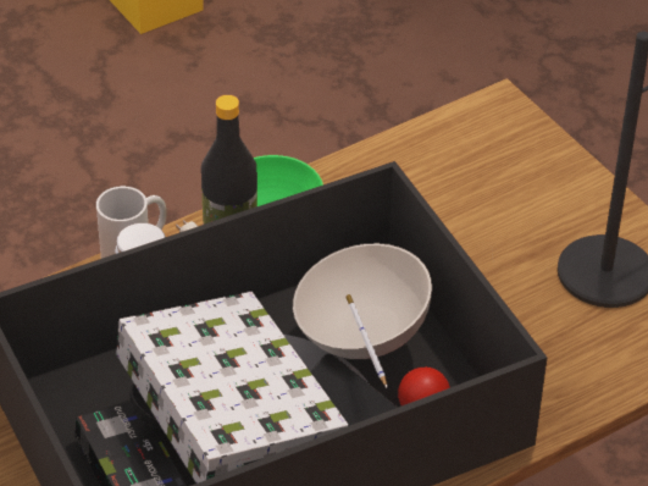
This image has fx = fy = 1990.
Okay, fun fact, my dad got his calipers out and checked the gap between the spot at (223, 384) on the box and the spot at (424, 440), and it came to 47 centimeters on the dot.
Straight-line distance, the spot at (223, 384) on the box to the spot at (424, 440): 47 centimeters.
